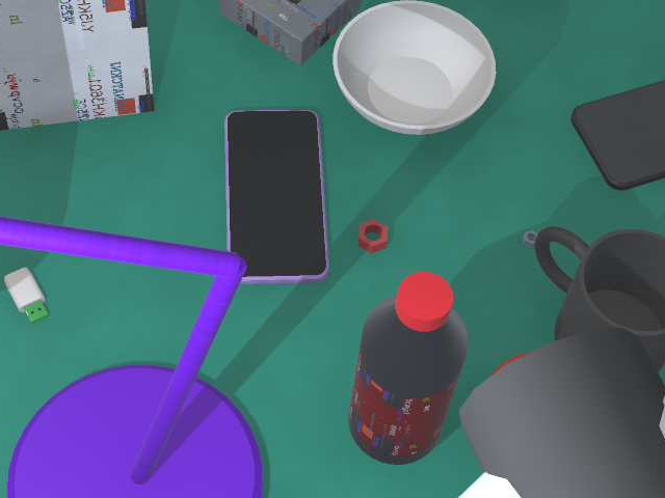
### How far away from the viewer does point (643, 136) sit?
1.006m

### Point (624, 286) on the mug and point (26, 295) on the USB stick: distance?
0.398m

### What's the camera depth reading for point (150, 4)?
1.054m

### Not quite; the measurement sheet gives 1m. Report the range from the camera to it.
1m

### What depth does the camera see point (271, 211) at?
0.906m

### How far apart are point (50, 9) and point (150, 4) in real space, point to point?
0.165m

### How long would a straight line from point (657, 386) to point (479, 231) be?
0.432m

